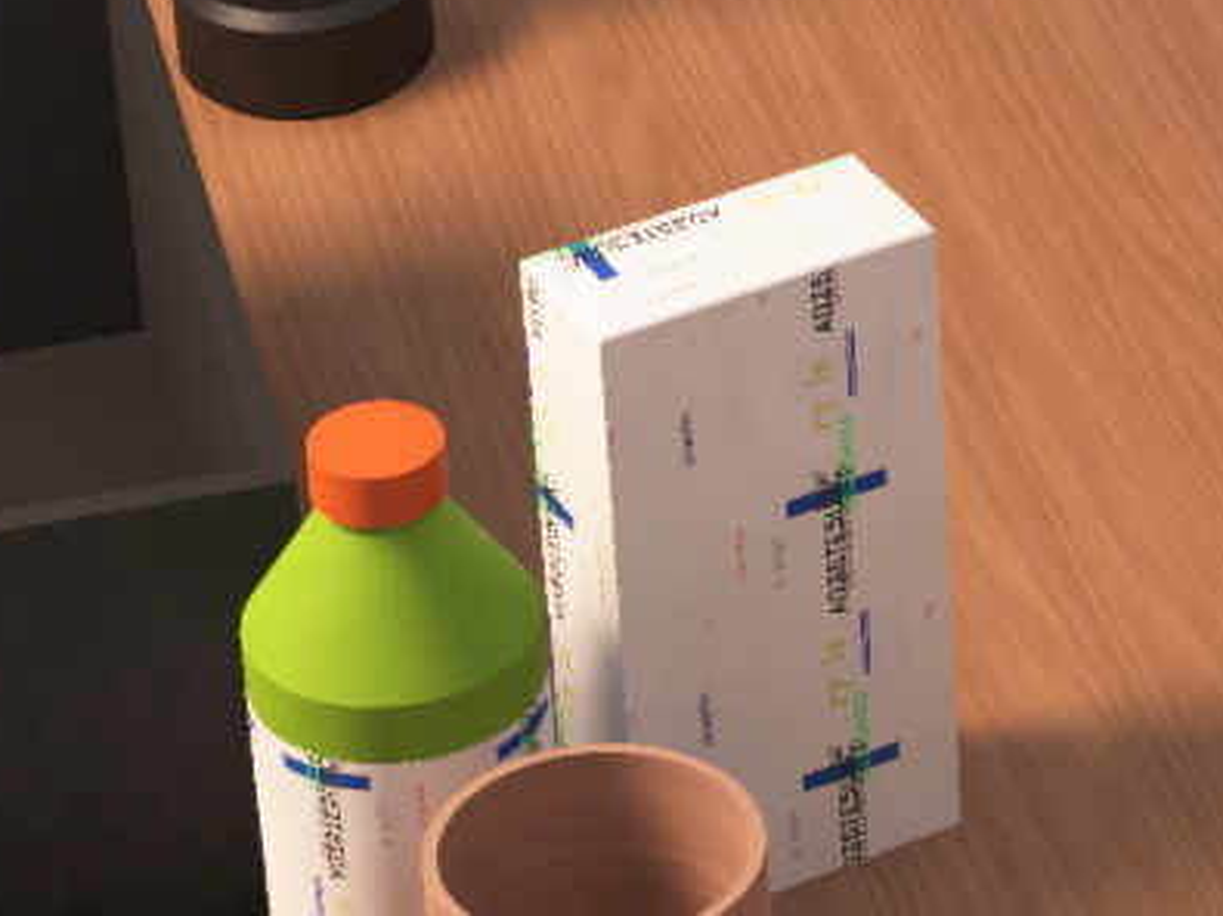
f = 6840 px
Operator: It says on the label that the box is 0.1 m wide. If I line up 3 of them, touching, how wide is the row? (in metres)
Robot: Going by the figure you gave, it's 0.3 m.
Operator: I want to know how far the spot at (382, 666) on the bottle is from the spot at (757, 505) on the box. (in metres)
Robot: 0.11 m
